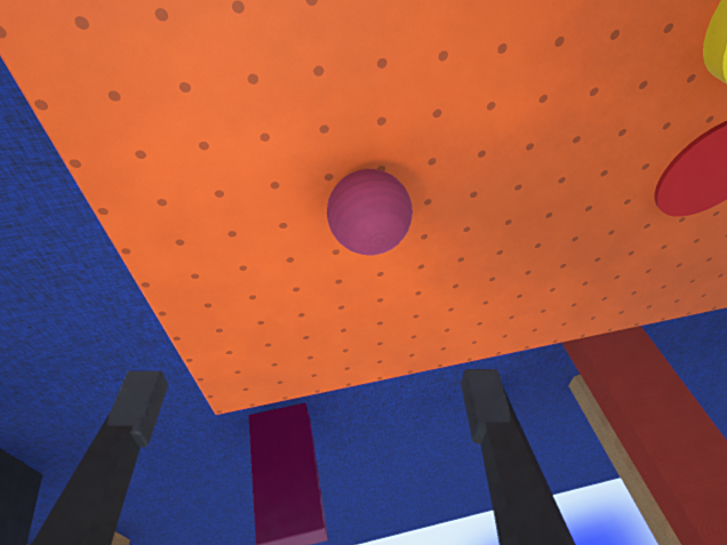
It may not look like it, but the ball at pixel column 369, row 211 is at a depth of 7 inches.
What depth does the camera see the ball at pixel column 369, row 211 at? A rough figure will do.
7 inches
